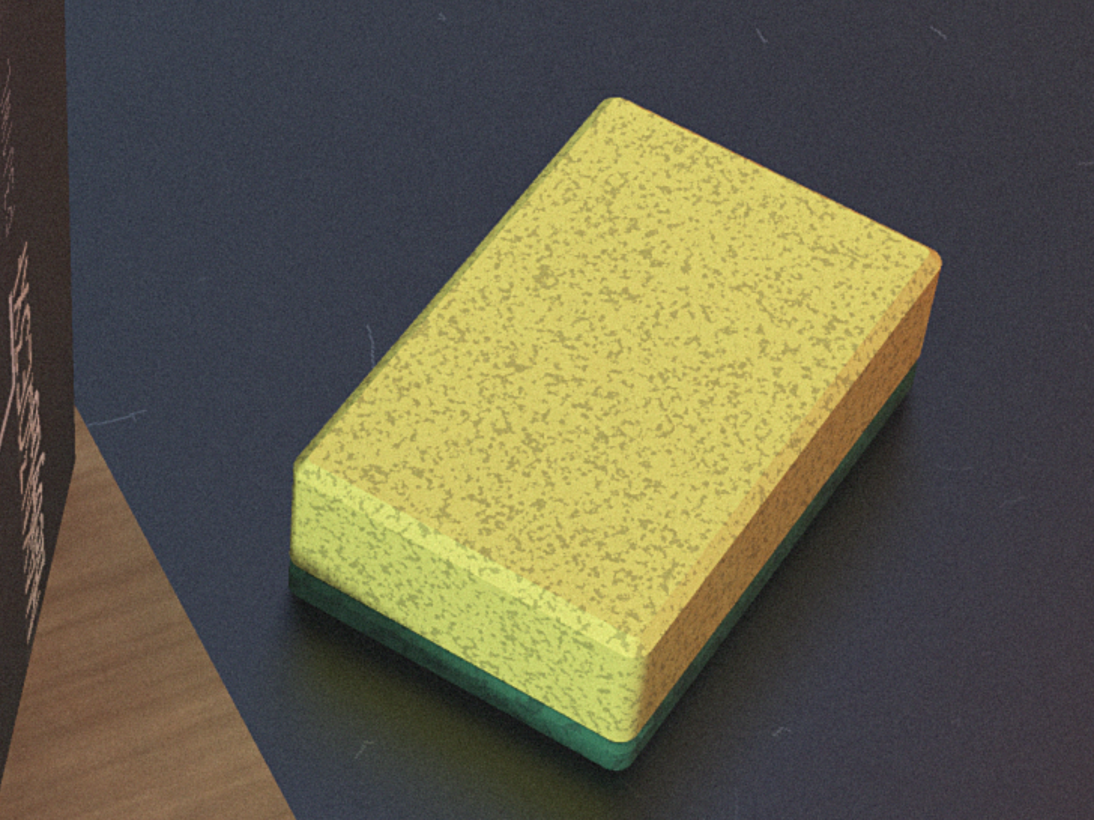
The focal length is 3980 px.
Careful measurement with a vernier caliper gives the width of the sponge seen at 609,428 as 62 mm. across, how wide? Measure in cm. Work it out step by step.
True size ≈ 6.2 cm (as stated)
There's nothing to calculate: the width is 6.2 cm.
